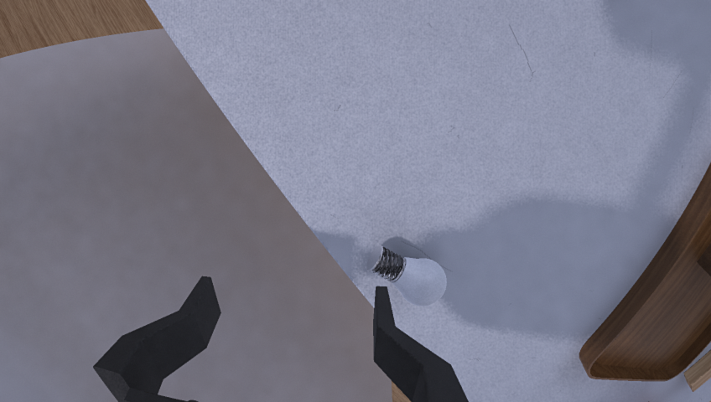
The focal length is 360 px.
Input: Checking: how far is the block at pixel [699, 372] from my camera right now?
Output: 24.6 cm
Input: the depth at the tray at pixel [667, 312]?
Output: 20.8 cm
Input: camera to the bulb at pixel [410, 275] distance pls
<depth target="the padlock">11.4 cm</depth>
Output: 16.7 cm
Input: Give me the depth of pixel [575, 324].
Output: 21.2 cm
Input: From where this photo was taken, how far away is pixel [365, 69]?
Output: 14.3 cm
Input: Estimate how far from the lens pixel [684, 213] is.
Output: 16.8 cm
